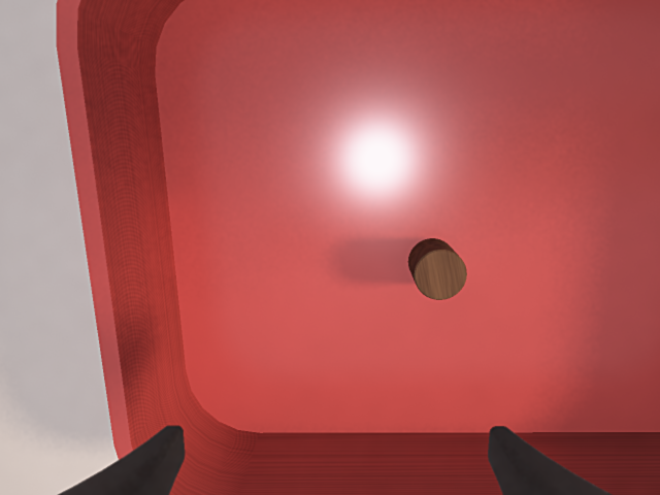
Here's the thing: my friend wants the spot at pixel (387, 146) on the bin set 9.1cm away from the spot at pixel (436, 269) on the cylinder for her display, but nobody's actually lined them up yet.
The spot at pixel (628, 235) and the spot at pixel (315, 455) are 17.8cm apart.
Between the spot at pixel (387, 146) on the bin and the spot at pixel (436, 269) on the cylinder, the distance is 5.9cm.
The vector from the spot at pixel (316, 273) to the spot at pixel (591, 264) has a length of 12.8cm.
